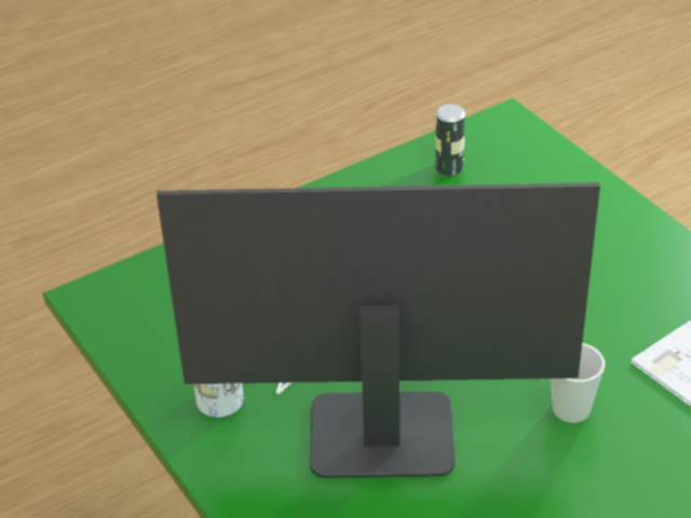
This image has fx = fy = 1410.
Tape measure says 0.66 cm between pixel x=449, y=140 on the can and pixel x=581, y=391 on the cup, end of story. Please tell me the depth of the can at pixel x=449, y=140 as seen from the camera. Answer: 2.61 metres
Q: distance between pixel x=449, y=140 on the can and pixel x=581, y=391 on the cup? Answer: Roughly 0.66 metres. The 0.66 cm figure must have the wrong number or unit.
